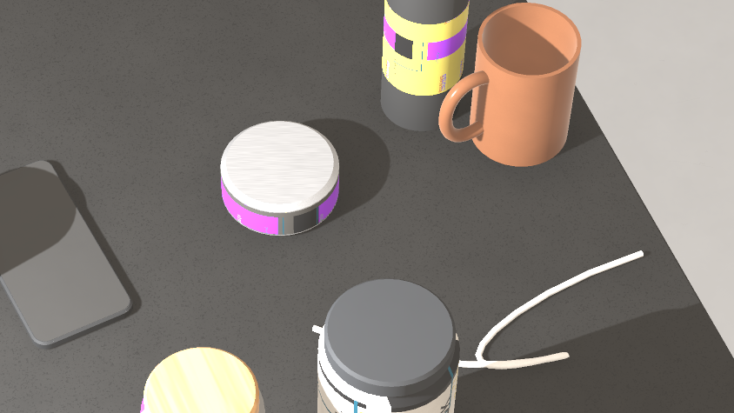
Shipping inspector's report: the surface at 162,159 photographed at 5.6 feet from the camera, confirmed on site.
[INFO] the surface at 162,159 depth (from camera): 5.6 feet
